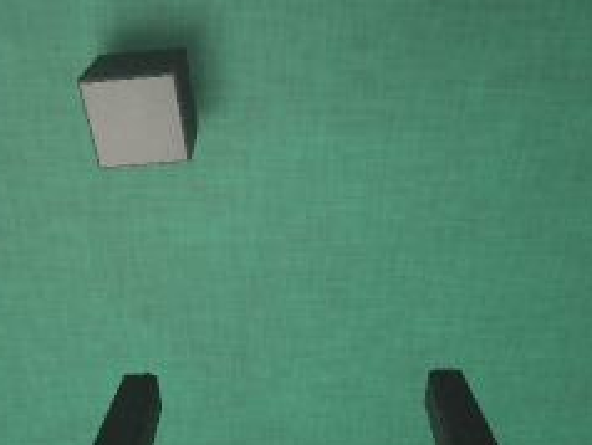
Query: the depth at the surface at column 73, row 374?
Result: 313 mm.
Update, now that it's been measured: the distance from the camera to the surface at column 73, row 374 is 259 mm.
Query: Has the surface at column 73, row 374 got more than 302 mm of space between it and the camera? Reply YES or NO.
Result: NO.
